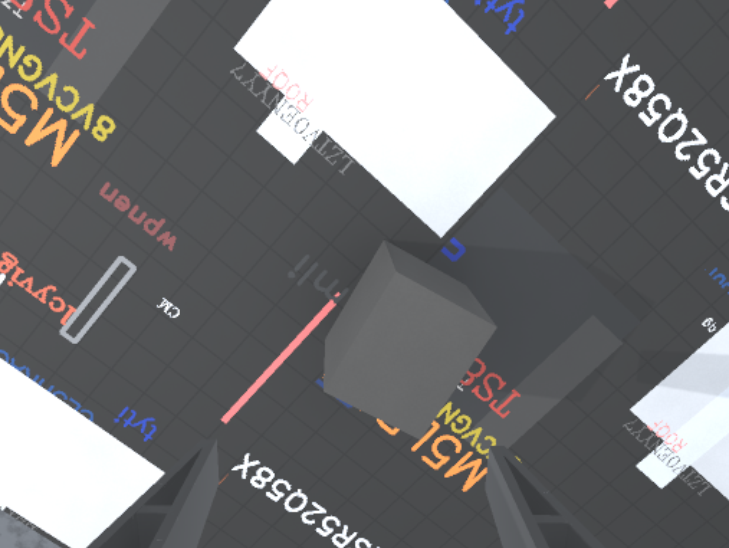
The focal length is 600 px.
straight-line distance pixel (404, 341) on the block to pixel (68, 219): 12.7 cm.
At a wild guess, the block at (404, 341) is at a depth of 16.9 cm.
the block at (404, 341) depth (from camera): 17.9 cm.
